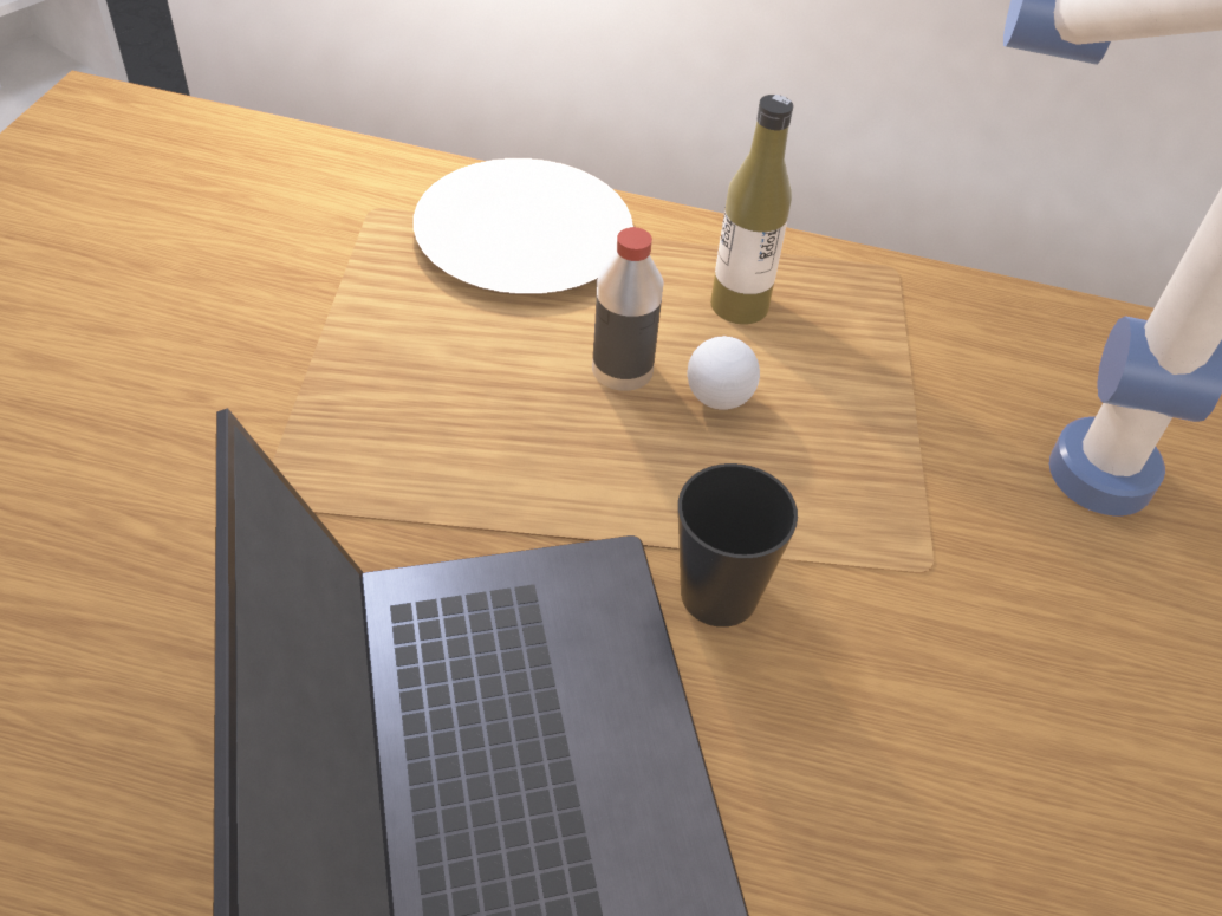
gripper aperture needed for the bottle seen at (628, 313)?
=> 56 mm
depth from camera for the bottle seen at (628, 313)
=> 1013 mm
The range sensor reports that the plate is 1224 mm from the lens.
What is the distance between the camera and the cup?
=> 932 mm
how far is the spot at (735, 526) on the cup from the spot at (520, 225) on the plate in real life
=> 470 mm
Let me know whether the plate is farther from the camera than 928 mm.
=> yes
